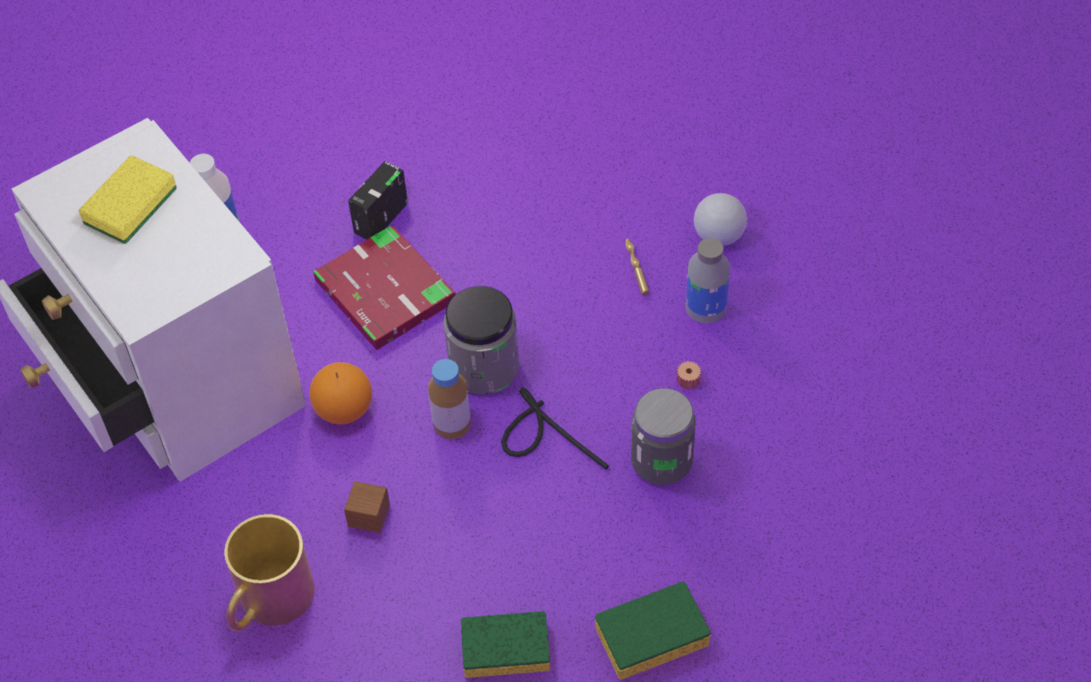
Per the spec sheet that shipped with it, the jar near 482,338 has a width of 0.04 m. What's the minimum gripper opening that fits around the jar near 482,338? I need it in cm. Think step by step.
Actual size = 4.0 cm (given)
No estimate is needed, so the answer is 4.0 cm.
